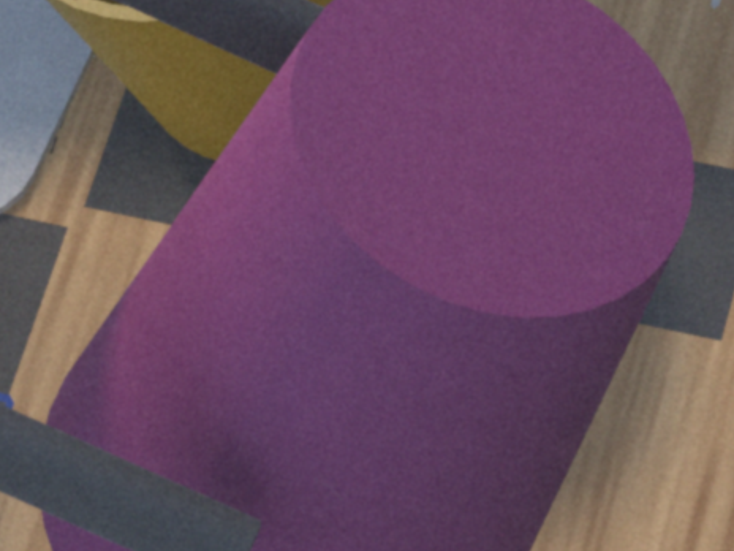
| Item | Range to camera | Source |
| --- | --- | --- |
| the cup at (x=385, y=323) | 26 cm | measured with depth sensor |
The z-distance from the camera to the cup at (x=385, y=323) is 26 cm.
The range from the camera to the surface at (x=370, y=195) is 25.9 cm.
